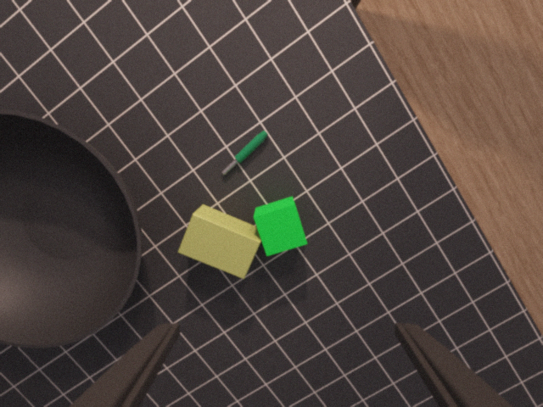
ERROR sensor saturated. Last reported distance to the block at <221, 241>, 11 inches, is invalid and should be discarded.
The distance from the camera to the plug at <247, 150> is 10.5 inches.
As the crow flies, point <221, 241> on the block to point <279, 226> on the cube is 2 inches.
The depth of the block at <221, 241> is 9.9 inches.
